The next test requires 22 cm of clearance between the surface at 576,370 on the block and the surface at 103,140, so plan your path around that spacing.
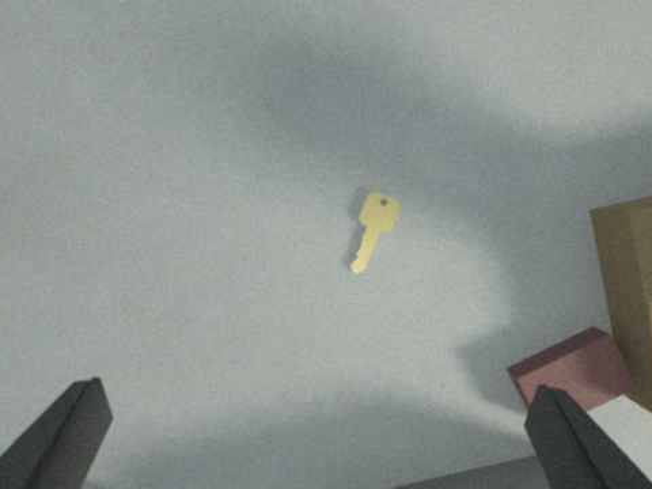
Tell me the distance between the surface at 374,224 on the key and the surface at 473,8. 12.2 cm
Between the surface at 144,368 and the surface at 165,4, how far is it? 19.7 cm
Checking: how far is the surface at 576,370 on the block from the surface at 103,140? 27.5 cm
